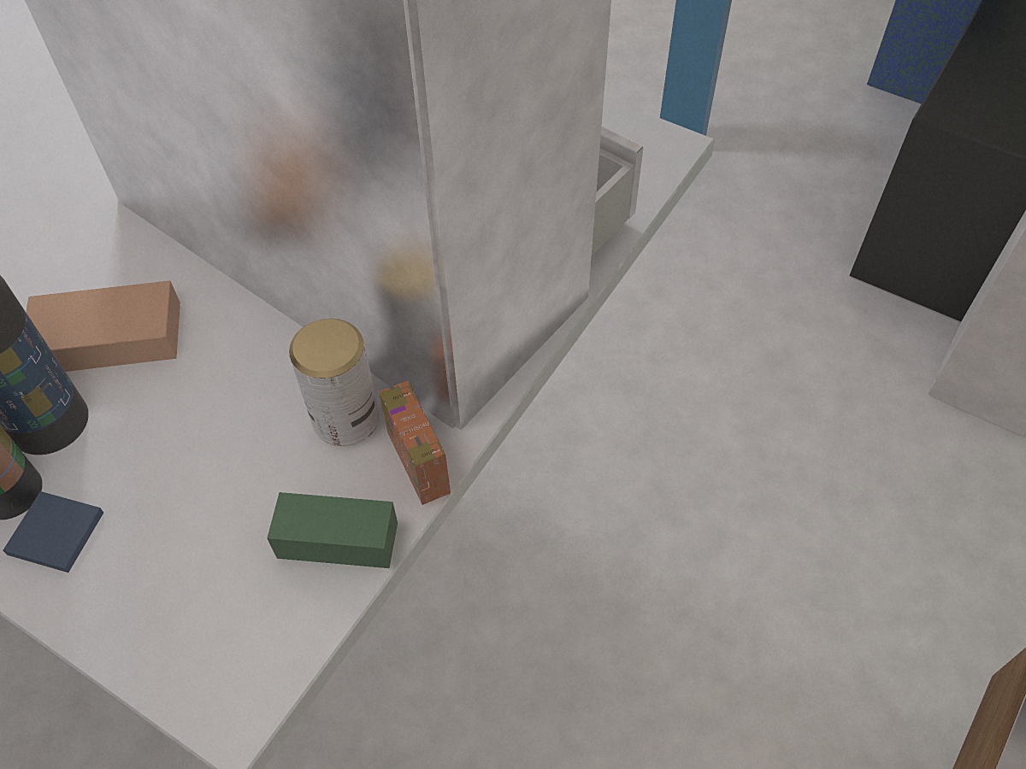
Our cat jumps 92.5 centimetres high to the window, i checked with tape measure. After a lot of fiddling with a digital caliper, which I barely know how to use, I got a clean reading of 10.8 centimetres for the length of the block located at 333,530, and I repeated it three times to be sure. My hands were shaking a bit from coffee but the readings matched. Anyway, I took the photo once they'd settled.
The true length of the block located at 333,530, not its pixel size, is 10.8 centimetres.
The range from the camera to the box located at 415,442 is 87.2 centimetres.
